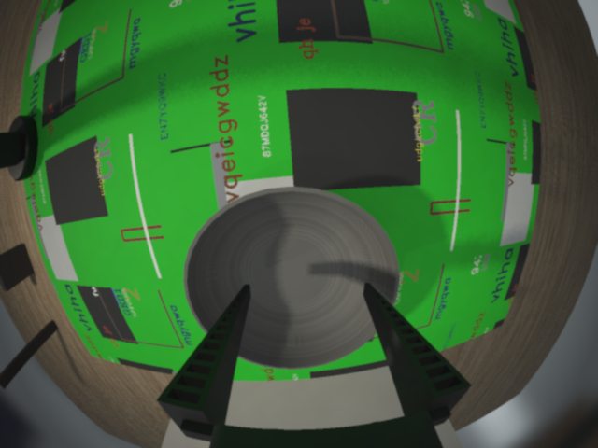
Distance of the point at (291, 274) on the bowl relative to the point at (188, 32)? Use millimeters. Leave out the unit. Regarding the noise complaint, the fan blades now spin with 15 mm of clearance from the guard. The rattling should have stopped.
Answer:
240
